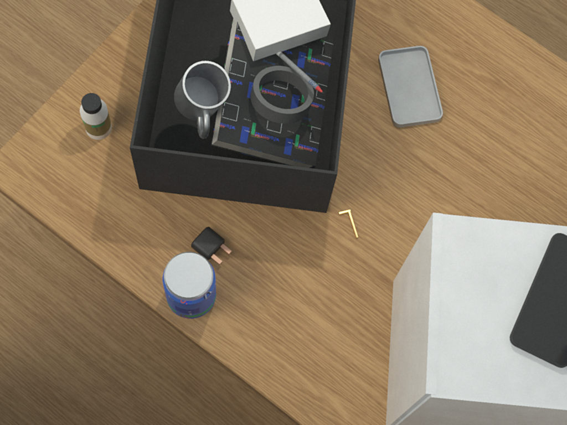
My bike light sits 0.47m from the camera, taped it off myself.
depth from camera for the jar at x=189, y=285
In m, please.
1.46
